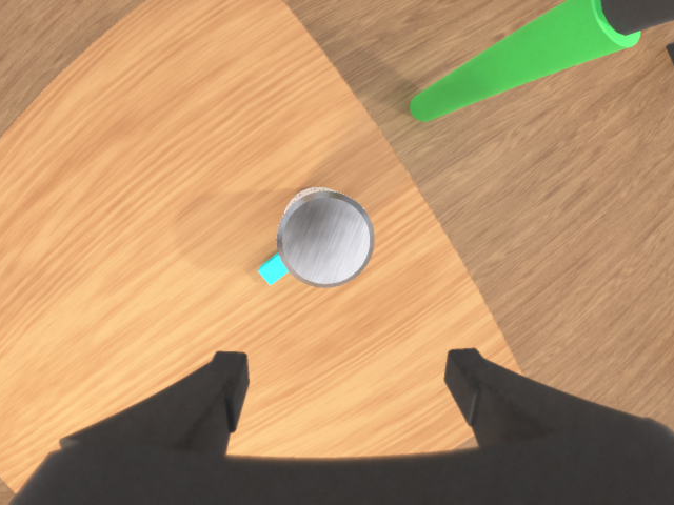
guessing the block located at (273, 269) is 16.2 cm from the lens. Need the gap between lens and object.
36.9 cm
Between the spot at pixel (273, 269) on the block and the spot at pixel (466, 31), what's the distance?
118.2 cm
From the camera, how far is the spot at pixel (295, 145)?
36.9 cm
